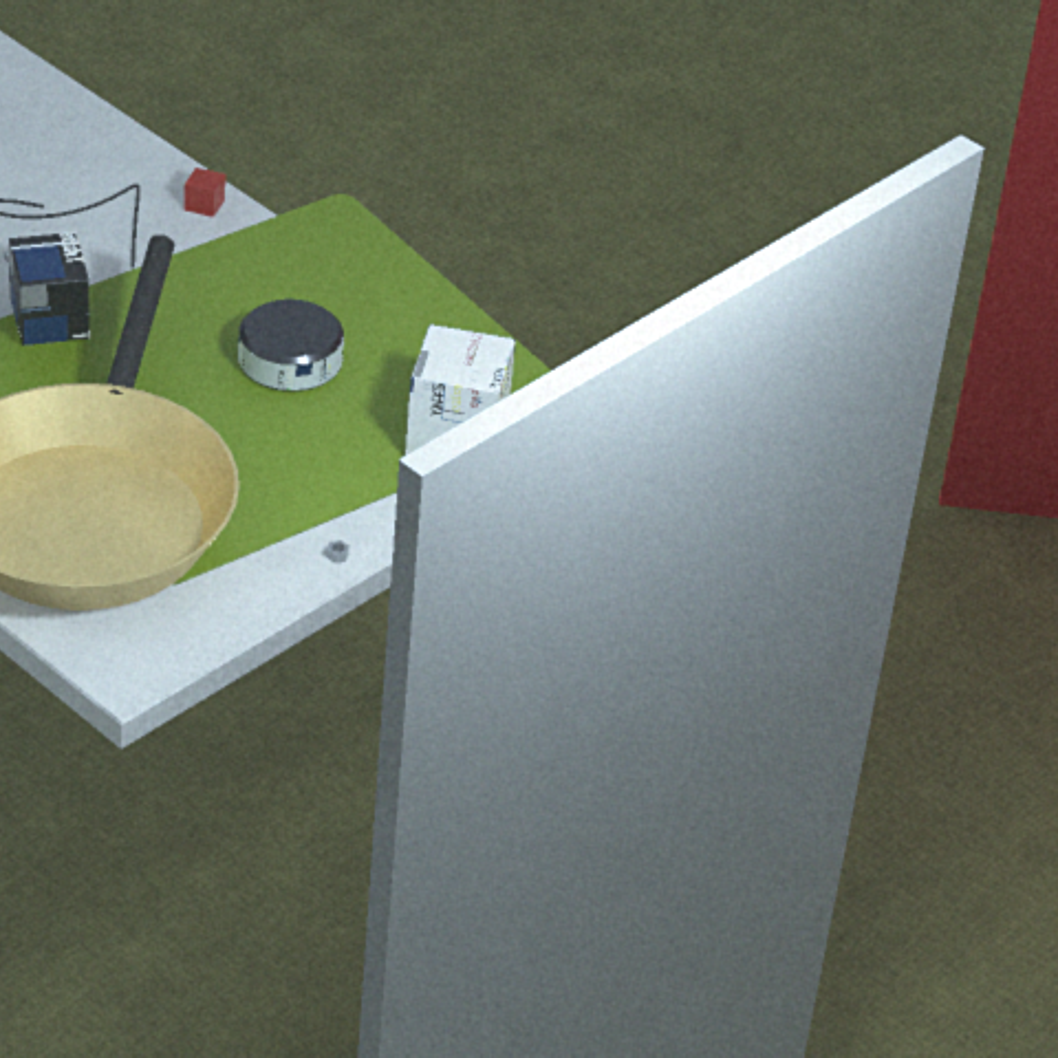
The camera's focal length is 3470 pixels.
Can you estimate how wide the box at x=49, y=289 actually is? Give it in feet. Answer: About 0.2 feet.
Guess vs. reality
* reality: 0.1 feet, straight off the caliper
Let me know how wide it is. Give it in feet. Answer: 0.1 feet.
